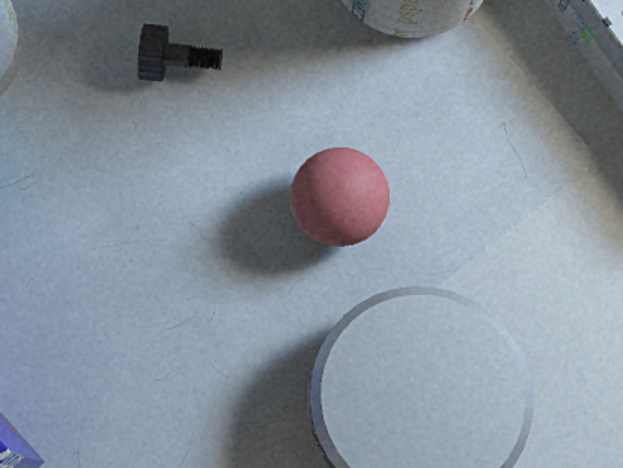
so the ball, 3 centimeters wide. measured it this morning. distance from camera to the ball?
The camera is 39 centimeters from the ball.
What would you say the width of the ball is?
I'll go with the given 3 centimeters.
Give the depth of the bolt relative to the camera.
That's 42 centimeters.
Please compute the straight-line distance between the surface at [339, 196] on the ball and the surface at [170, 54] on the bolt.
It comes to 8 centimeters.
